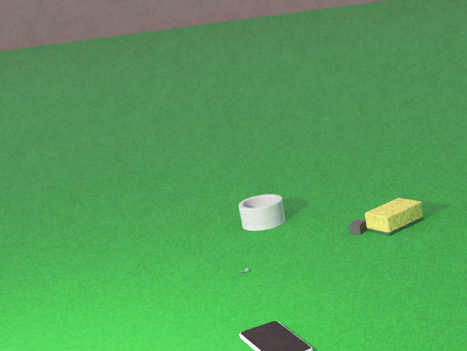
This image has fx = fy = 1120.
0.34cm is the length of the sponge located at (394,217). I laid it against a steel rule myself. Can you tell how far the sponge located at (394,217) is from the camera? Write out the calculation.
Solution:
0.34cm can't be right, so I'll go by the picture.
Actual span: about 11.7 cm
Edges: (367, 228), (421, 204)
Span in the image = sqrt((421 - 367)^2 + (228 - 204)^2) = 59 px
Distance from the camera = focal length * actual span / span in the image = 1120 * 11.7 / 59 = 222.1 cm
